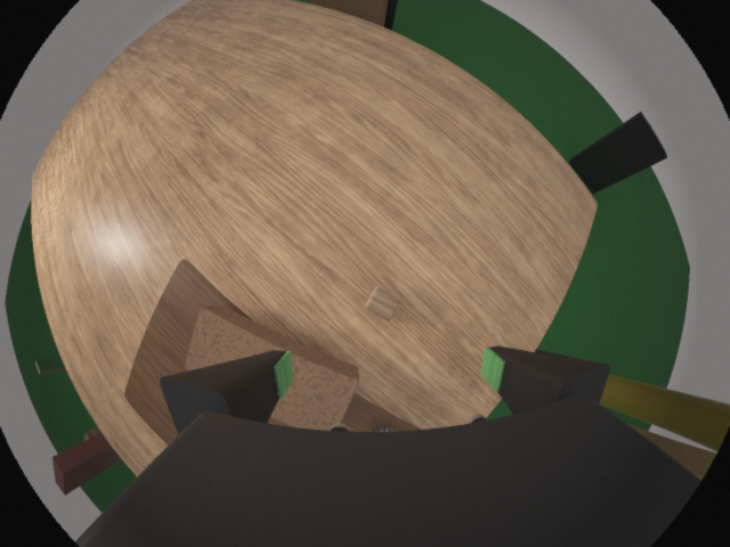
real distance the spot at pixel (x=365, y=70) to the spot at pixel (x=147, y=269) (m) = 0.52
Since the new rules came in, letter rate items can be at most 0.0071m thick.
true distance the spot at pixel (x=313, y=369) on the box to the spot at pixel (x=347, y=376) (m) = 0.04
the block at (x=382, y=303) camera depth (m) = 0.28
